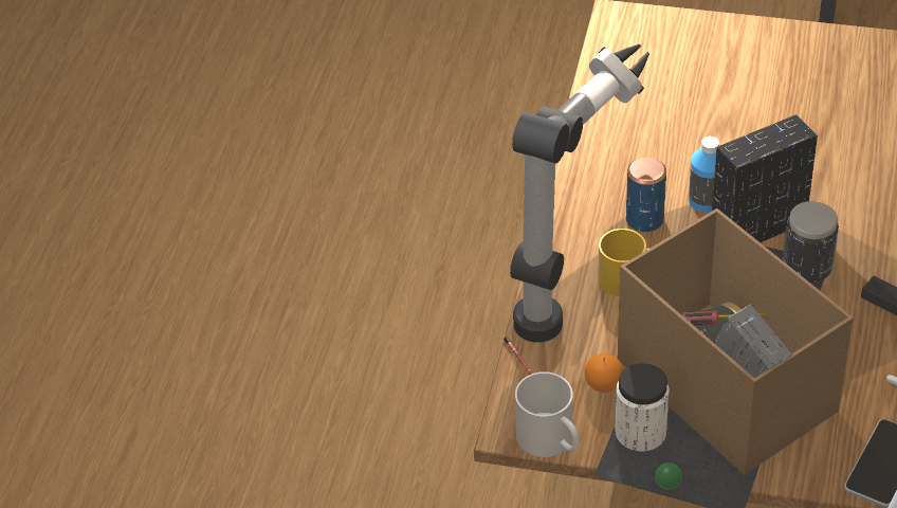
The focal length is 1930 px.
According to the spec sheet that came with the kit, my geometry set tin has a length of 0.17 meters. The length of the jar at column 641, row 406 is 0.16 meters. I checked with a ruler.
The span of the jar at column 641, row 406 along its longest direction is 0.16 meters.
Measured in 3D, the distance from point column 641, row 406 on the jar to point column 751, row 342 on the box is 0.23 meters.
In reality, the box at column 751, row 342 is 0.11 meters wide.
